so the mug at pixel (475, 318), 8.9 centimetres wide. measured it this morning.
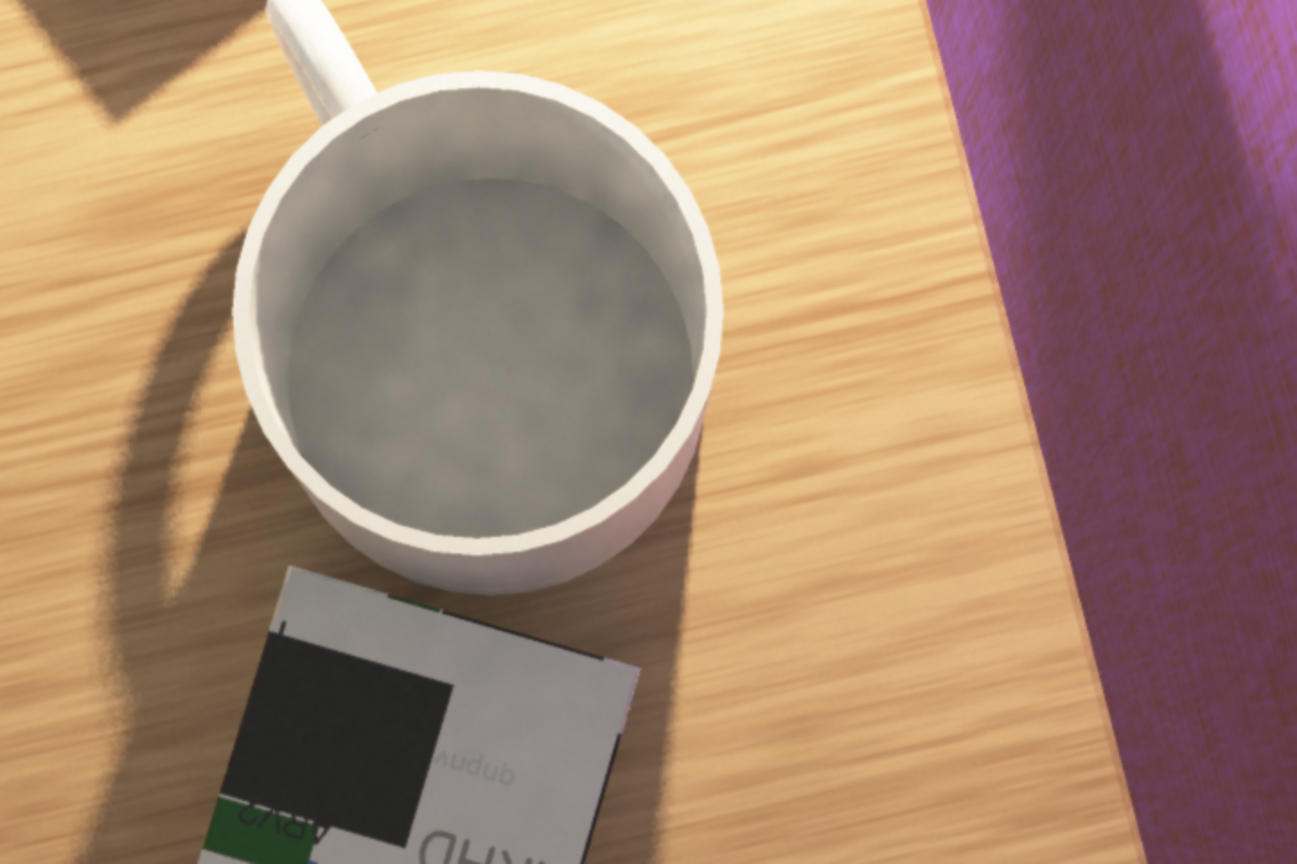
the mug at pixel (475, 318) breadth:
8.9 centimetres.
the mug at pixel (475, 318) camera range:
72.5 centimetres.
